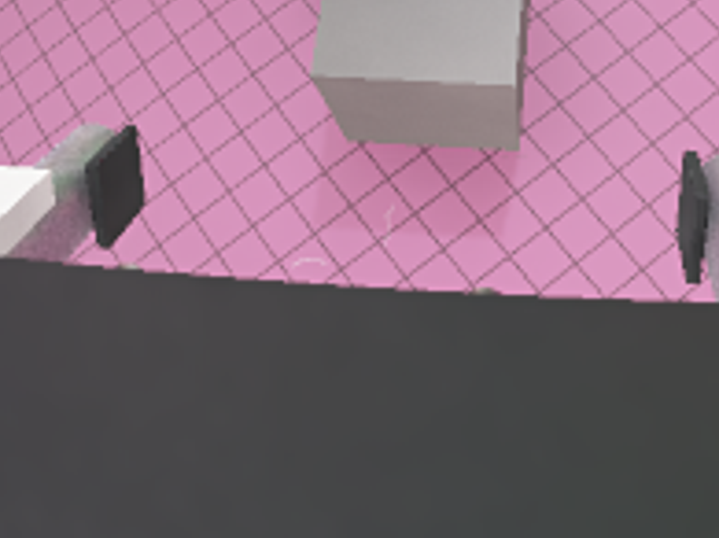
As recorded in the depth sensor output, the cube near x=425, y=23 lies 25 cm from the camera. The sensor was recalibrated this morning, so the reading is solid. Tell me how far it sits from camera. 25 cm.
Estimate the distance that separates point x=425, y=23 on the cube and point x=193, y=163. Approx. 9.5 cm.
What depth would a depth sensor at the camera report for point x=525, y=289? Approx. 28.4 cm.
